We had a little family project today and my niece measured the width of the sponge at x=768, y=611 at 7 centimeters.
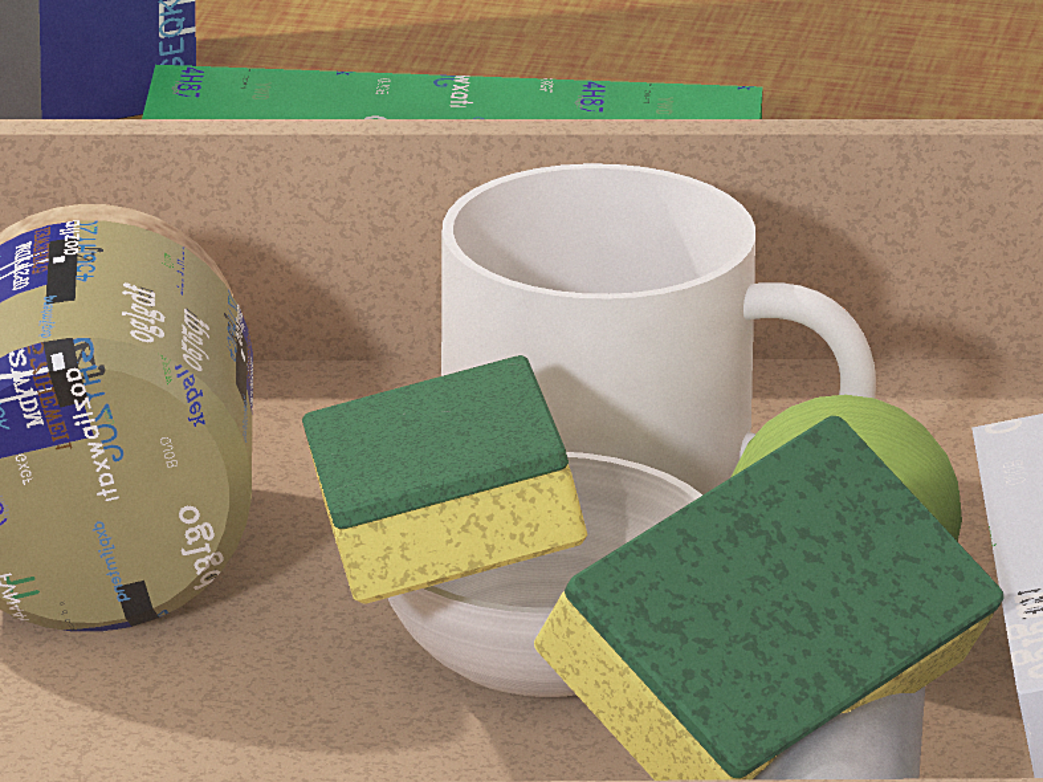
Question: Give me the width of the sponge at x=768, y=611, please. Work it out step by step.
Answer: Actual size ≈ 7.0 cm, as given
Answer: 7.0 cm
